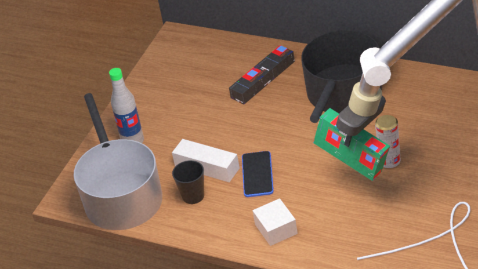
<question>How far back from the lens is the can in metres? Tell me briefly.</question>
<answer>3.14 metres from the camera.</answer>
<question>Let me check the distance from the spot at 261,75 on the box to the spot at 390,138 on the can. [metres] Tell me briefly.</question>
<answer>About 0.47 metres, straight-line.</answer>
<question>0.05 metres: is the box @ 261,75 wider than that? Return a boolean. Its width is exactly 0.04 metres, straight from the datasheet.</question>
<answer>False</answer>
